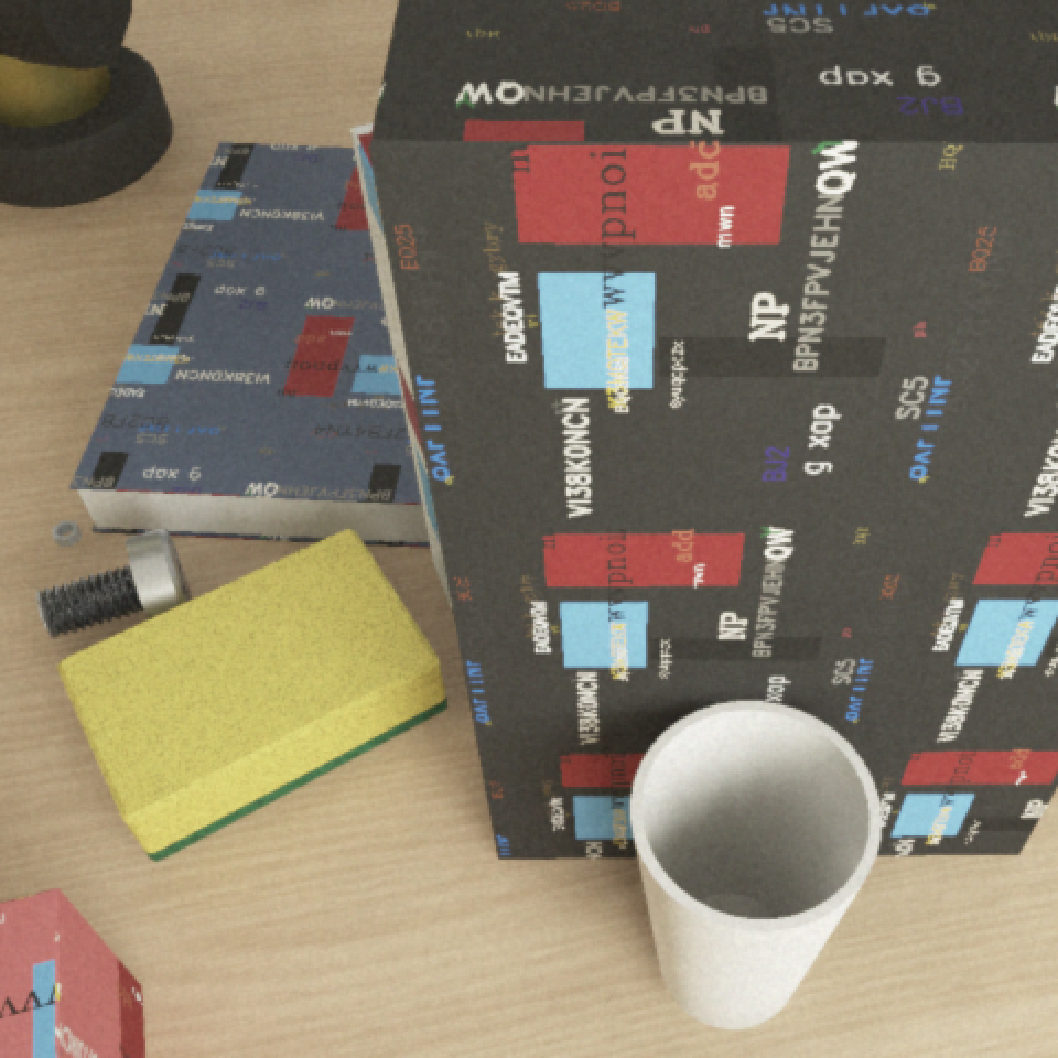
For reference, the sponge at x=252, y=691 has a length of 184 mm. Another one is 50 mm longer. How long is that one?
It works out to 234 mm.
